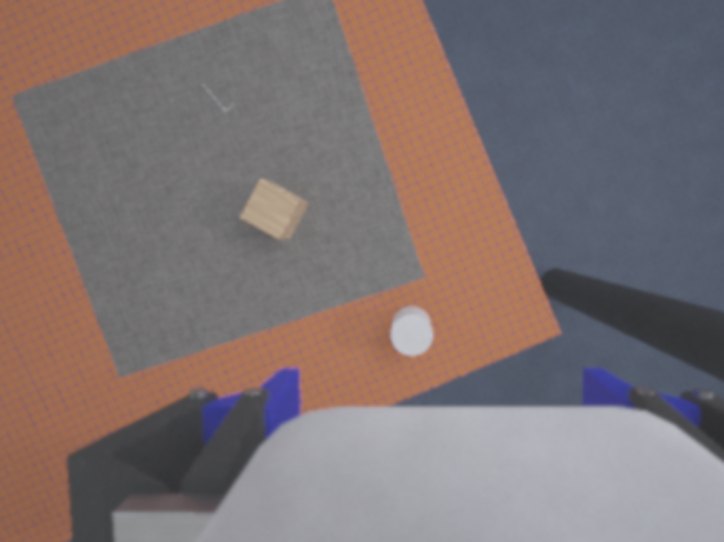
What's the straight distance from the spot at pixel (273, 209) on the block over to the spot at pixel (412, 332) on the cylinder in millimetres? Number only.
170

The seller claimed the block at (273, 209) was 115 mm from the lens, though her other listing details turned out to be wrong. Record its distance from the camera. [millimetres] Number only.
407

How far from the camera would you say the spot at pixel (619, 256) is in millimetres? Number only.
1200

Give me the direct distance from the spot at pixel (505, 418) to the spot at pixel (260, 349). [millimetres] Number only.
426

